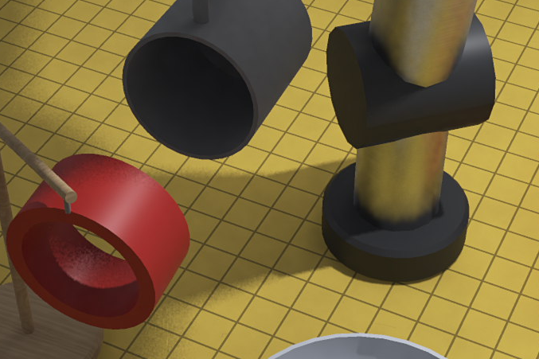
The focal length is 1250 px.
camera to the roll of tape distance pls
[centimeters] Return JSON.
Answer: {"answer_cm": 69}
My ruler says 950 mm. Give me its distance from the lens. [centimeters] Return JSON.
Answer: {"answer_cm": 95}
